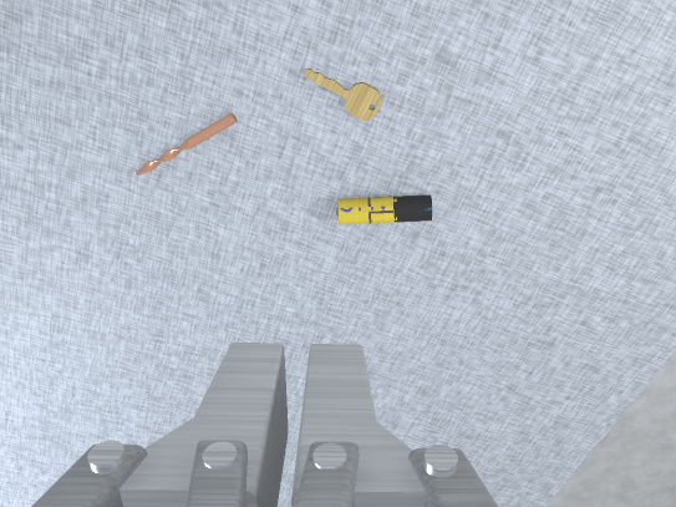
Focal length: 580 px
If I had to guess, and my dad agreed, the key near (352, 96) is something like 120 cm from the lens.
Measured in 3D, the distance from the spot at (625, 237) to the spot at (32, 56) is 41.9 cm.
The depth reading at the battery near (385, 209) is 40 cm.
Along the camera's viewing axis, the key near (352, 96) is 37.9 cm out.
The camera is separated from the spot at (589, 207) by 41 cm.
